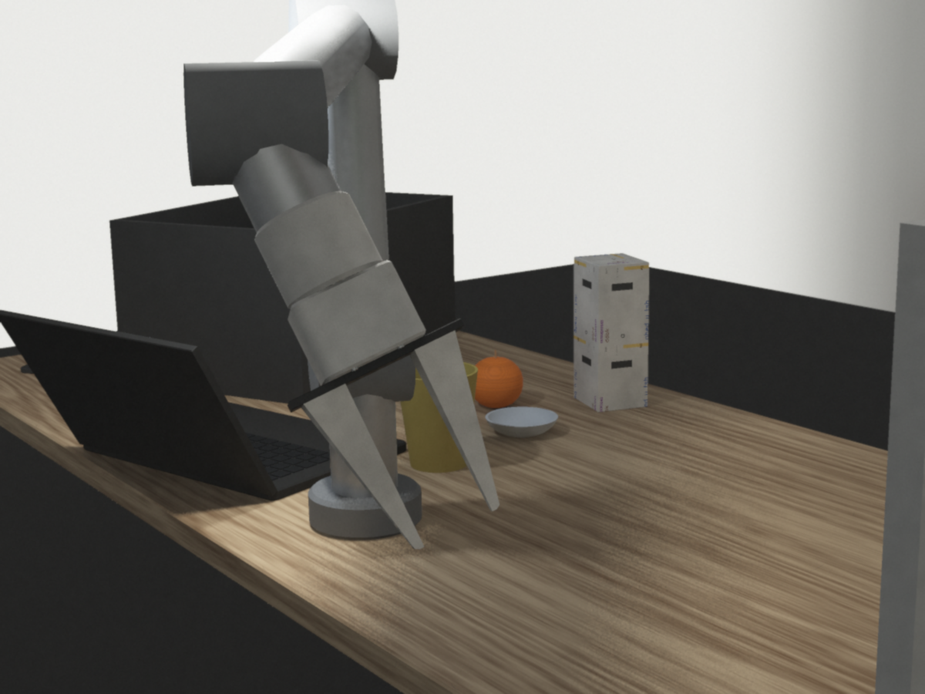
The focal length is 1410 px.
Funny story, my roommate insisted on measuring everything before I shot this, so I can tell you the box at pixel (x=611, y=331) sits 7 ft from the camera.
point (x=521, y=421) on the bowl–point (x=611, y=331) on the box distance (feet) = 0.6
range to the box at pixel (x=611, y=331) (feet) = 7
